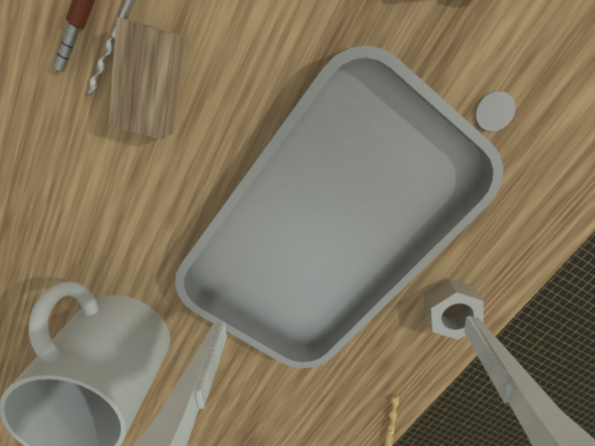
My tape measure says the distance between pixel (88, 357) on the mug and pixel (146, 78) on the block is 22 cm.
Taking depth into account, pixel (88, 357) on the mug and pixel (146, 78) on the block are 22 cm apart.
